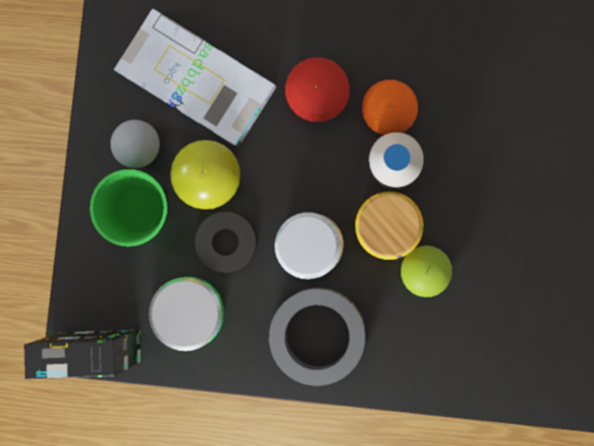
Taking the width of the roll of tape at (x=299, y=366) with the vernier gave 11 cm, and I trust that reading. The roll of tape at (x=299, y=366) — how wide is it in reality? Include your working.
Physical span: about 11.0 cm, as given
No estimate is needed, so the answer is 11.0 cm.
